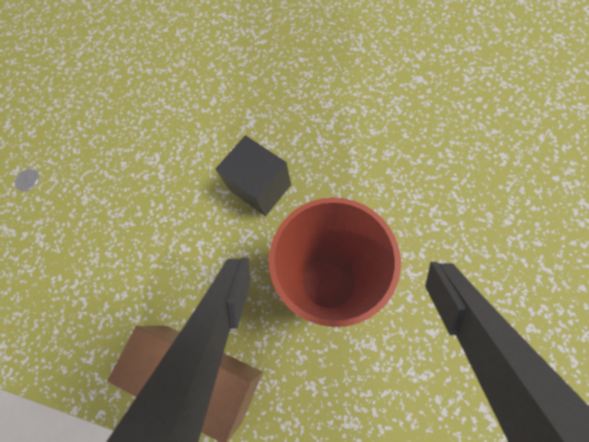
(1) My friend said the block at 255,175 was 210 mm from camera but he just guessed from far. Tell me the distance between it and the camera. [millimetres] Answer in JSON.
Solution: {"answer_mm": 239}
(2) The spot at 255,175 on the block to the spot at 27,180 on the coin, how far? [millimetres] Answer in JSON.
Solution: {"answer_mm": 230}
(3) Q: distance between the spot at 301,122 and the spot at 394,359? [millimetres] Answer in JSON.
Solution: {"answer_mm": 214}
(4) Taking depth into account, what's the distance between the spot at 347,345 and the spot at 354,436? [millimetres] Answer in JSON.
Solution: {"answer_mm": 58}
